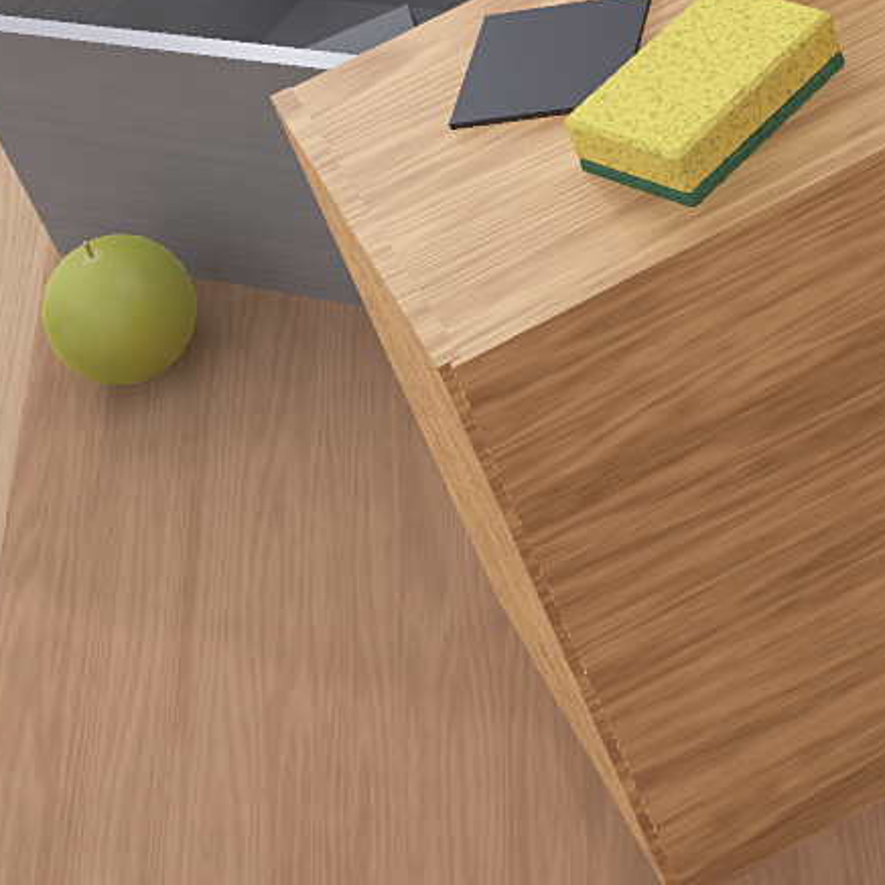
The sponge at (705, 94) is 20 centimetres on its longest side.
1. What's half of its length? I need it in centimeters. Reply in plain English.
It works out to 10 centimetres.
